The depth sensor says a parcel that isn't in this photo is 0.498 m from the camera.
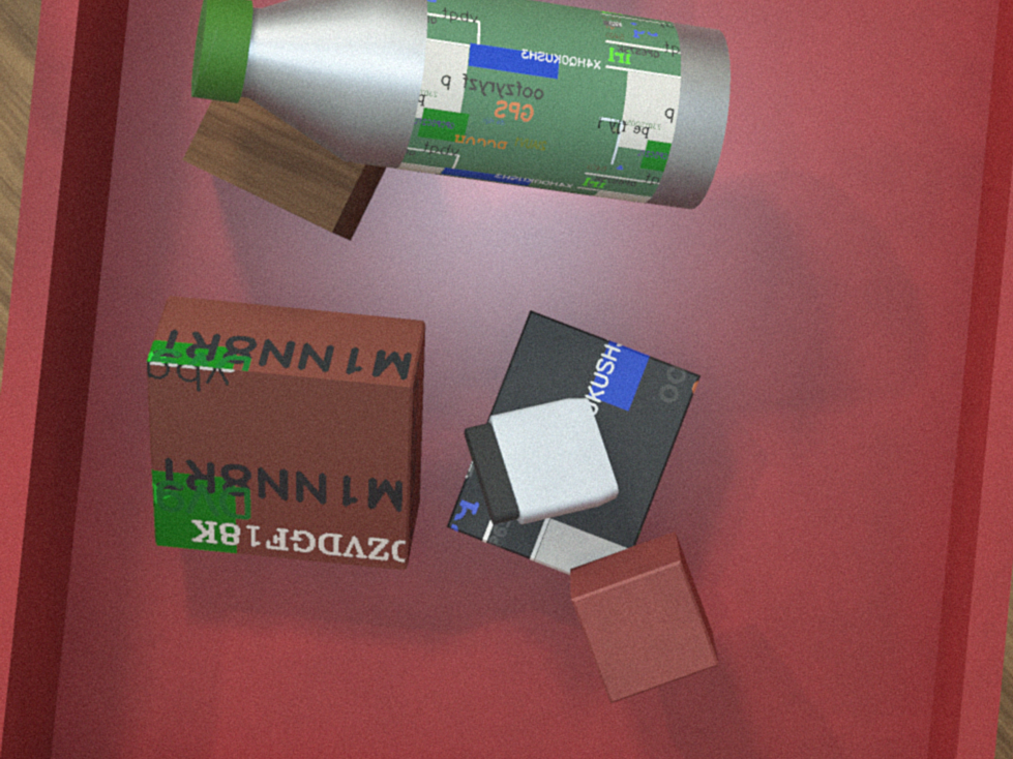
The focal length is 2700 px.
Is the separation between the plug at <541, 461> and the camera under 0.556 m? Nope
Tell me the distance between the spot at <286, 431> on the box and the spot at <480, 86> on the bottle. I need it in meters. Approx. 0.124 m
